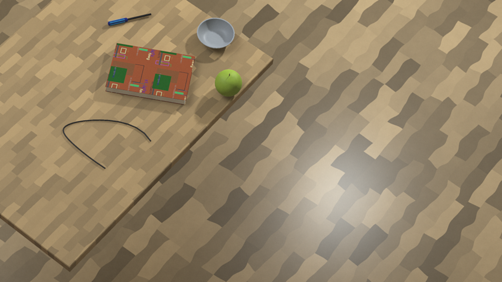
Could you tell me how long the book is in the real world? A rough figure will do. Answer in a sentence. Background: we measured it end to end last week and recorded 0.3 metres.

It's 0.3 metres long.

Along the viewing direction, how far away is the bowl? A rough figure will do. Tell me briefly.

Depth: 4.8 metres.

